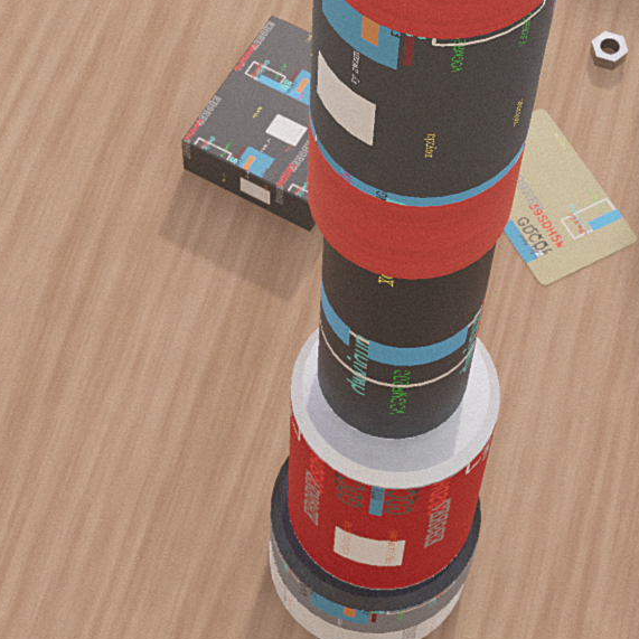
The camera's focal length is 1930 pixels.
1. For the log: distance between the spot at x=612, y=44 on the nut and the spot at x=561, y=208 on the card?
100 mm
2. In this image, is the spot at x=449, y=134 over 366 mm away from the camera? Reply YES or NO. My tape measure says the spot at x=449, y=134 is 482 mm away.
YES
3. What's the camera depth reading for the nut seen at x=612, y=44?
968 mm
